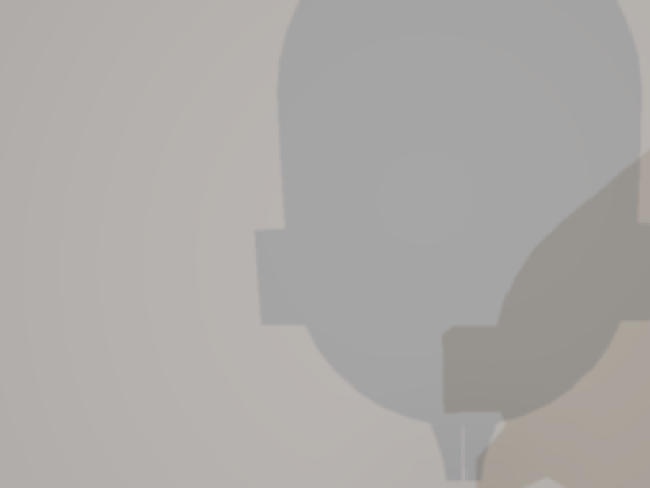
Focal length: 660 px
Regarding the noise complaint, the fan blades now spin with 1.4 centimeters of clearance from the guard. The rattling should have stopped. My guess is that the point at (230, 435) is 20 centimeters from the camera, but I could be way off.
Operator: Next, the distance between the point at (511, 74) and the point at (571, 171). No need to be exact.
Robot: I get 3 centimeters.
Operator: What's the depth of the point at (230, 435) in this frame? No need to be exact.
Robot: About 18 centimeters from the camera.
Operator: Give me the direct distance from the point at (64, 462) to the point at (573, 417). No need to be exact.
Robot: Roughly 16 centimeters.
